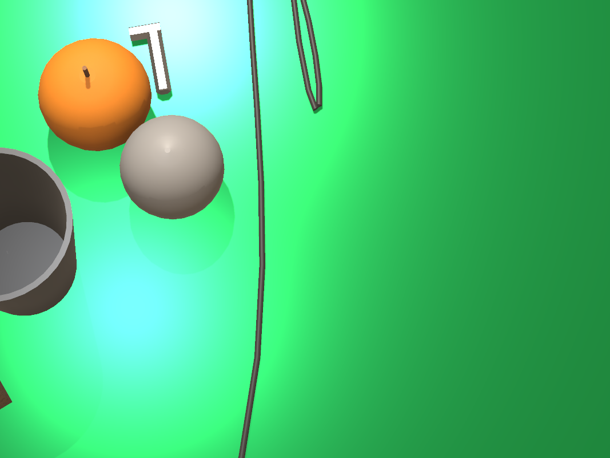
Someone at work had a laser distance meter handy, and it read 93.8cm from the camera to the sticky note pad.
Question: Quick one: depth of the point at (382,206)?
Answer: 75.1cm

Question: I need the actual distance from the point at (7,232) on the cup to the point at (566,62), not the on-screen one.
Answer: 33.5cm

